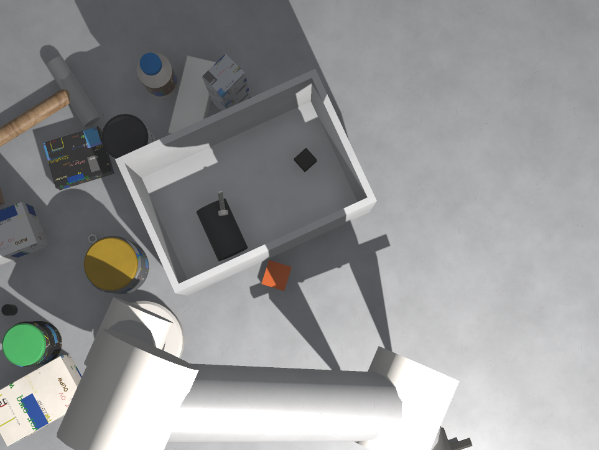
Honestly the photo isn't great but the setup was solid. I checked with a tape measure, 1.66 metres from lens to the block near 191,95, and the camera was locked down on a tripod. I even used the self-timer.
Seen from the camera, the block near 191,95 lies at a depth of 1.66 metres.
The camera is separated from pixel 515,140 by 1.69 metres.
